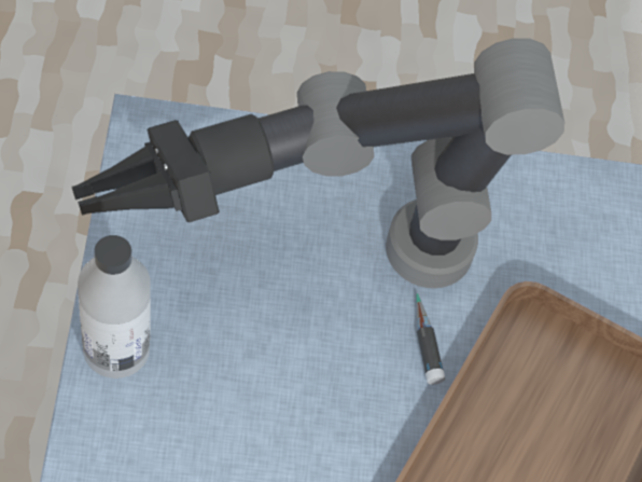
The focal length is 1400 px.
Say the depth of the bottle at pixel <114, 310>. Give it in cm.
about 116 centimetres
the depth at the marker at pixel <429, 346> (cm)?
about 129.9 centimetres
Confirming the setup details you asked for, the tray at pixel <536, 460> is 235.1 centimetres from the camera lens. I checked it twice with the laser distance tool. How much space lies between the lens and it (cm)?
235.1 centimetres
